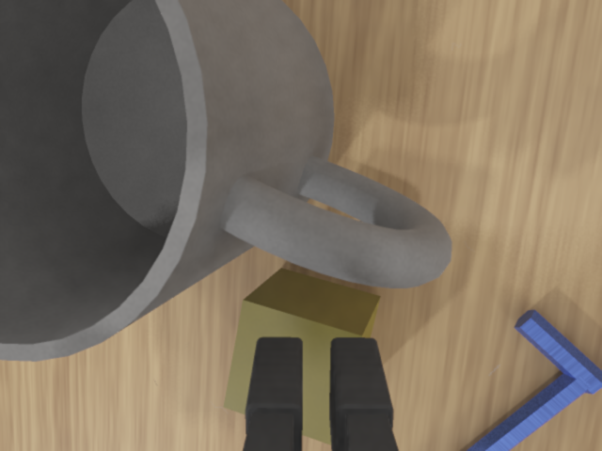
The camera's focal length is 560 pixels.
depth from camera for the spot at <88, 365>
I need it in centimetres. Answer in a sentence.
That's 18.9 centimetres.
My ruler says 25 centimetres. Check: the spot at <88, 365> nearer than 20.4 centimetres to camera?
No
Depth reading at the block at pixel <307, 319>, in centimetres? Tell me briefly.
17.4 centimetres.
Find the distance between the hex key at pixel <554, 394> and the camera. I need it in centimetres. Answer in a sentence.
That's 18.8 centimetres.
